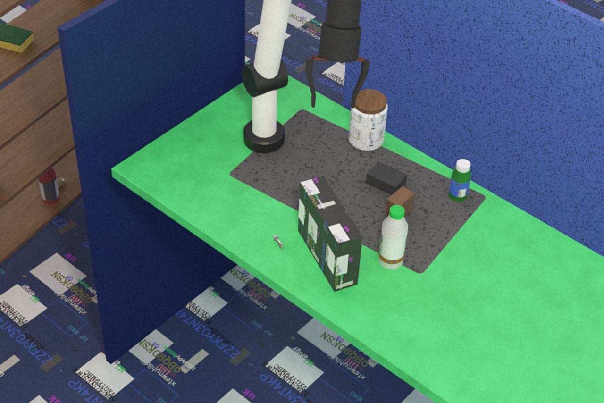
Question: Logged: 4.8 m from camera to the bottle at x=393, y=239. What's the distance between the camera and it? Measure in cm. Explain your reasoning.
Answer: Depth ≈ 480.0 cm (given)
So the depth is 480.0 cm.
